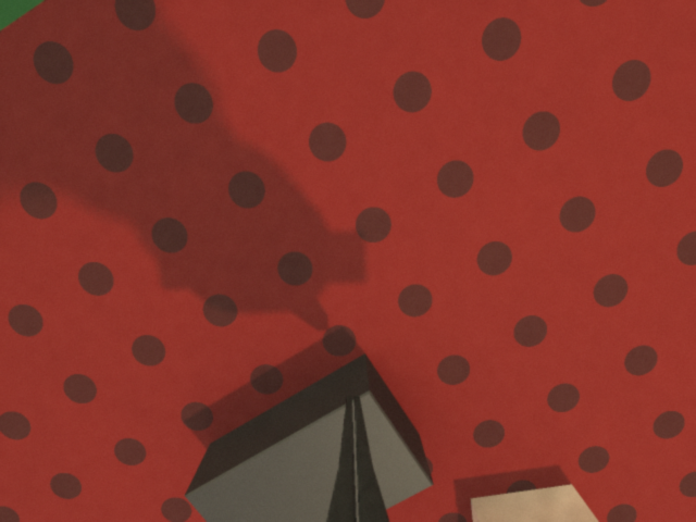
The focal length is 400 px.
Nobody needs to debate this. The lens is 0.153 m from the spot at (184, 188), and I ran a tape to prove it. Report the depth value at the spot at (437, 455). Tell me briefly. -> 0.18 m.
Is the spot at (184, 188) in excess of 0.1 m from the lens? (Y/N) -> Y
